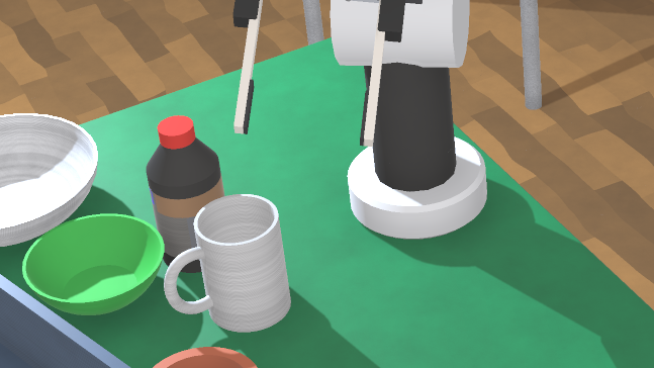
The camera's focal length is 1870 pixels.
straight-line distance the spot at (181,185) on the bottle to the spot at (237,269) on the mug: 0.3 feet
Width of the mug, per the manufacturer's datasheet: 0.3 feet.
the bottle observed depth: 4.8 feet
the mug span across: 0.3 feet
